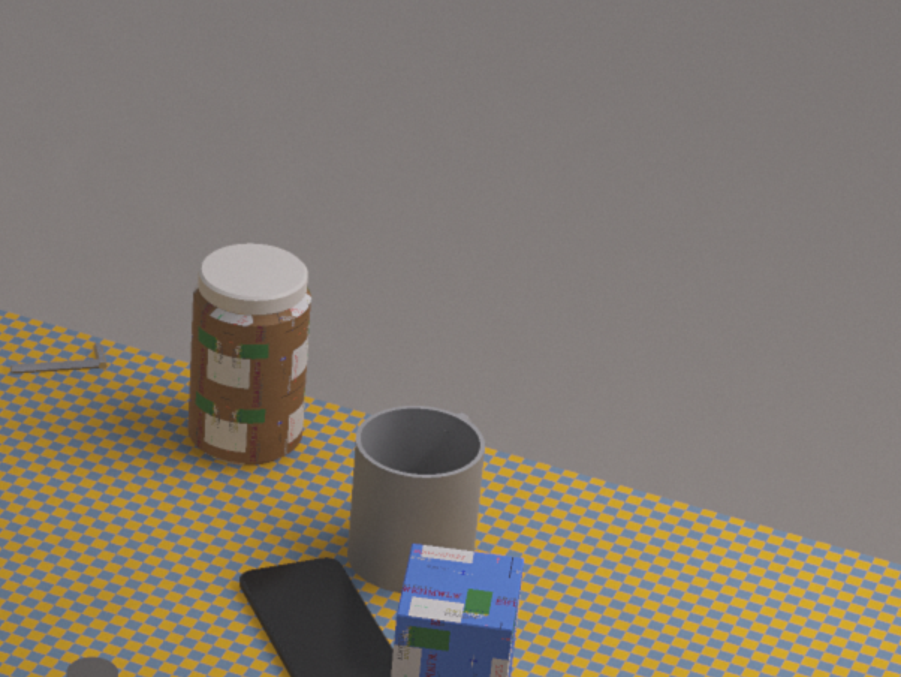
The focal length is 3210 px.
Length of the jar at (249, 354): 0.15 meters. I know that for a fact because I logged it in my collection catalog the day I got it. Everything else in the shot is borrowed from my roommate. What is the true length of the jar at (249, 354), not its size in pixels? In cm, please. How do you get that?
Physical span = 15.0 cm (as stated)
There's nothing to calculate: the length is 15.0 cm.
